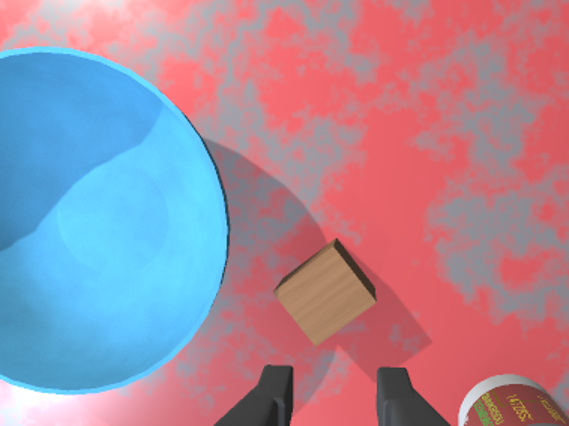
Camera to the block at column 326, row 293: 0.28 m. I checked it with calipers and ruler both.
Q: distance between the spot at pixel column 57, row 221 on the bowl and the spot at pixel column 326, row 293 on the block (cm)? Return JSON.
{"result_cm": 19.8}
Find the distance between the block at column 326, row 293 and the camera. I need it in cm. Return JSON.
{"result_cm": 28}
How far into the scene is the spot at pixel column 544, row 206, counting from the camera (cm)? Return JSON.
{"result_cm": 29.1}
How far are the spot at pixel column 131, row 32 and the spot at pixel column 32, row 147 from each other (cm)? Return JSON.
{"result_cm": 10.1}
